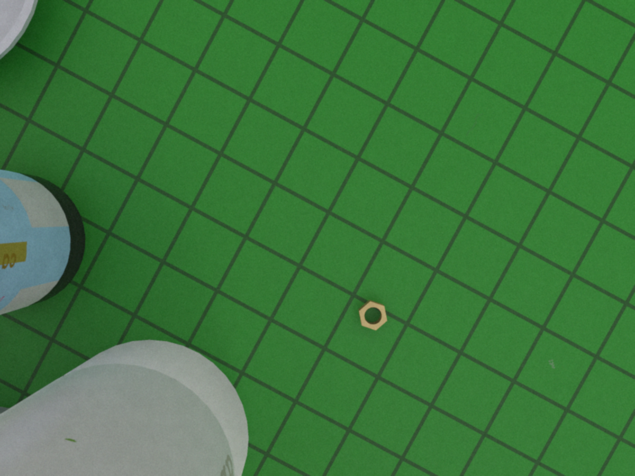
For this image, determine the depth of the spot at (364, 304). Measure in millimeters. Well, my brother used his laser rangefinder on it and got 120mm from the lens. From what you told me, 120mm.
